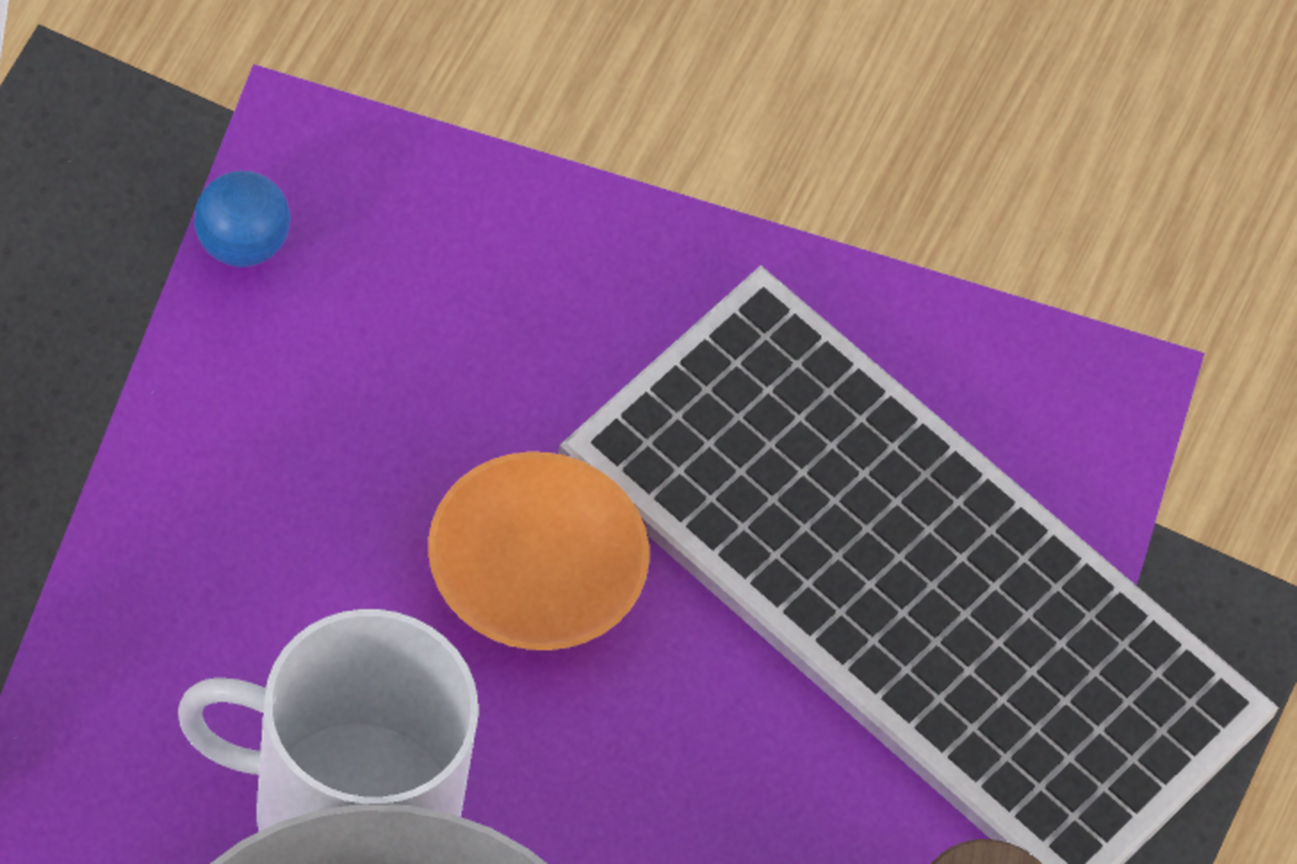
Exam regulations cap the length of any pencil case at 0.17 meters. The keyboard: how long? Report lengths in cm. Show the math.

Distance ≈ 208.3 cm
Edge pixels: (662, 355), (1177, 810)
Apparent span = √((1177 - 662)² + (810 - 355)²) = 687 px
Focal length ≈ 4820 px
Physical span = distance · apparent span / focal length = 208.3 · 687 / 4820 = 29.7 cm
